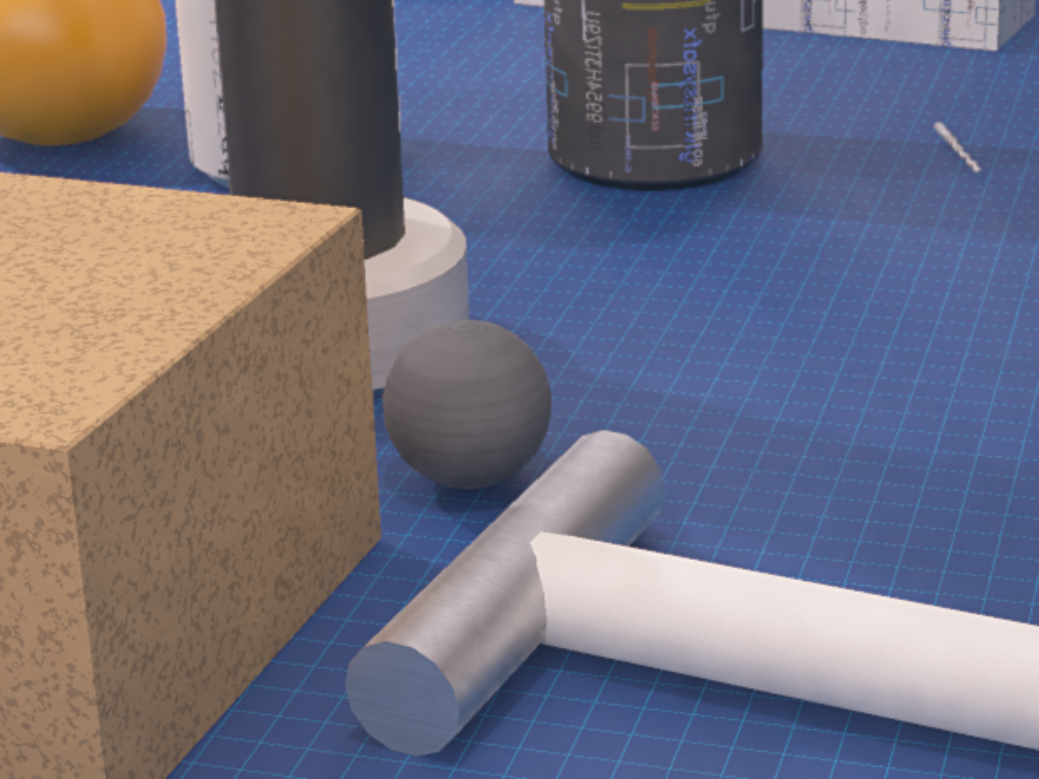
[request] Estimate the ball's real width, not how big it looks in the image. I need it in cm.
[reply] 4.1
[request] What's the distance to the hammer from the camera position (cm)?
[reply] 52.4
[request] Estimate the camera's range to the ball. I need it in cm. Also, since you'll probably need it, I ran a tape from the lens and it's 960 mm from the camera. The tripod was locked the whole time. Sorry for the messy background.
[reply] 96
